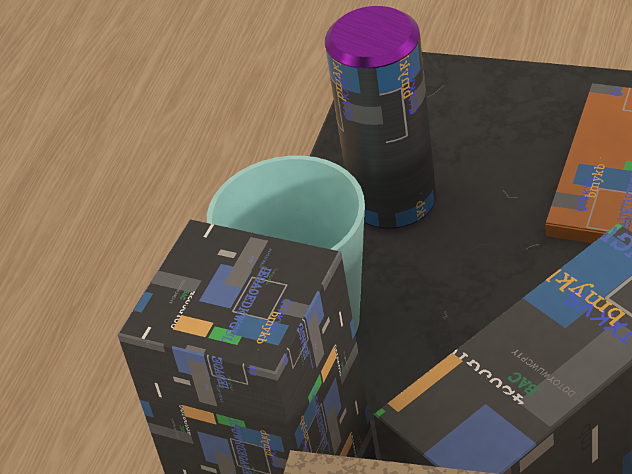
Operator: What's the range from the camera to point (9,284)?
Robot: 215.2 centimeters.
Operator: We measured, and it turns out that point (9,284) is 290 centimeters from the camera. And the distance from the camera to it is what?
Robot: 290 centimeters.
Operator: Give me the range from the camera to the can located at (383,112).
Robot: 115.3 centimeters.
